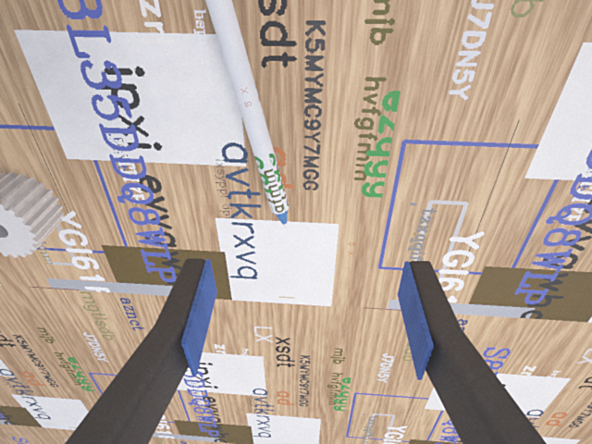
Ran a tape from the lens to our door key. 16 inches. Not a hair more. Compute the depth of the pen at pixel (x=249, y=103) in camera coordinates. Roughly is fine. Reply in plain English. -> The distance between the lens and the pen at pixel (x=249, y=103) is 6 inches.
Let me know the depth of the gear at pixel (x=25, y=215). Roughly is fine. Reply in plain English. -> The gear at pixel (x=25, y=215) sits 7 inches from the camera.
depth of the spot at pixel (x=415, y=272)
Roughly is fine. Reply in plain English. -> The depth of the spot at pixel (x=415, y=272) is 4 inches.
